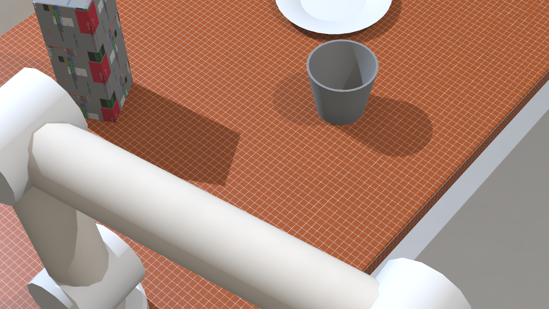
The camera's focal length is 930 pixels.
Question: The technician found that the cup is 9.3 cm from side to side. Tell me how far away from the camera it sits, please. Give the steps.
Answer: Actual span = 9.3 cm (given)
Opposite edges: (307, 70), (370, 91)
Apparent span = √((370 − 307)² + (91 − 70)²) = 66 px
Distance from the camera = focal length × actual span ÷ apparent span = 930 × 9.3 ÷ 66 = 131.0 cm
